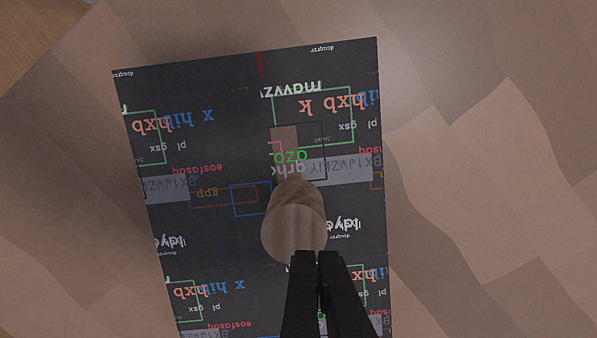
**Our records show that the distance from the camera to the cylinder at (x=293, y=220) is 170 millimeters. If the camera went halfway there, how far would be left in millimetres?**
It works out to 85 millimeters.

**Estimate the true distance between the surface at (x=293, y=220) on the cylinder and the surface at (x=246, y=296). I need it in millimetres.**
Straight line: 106 millimeters.

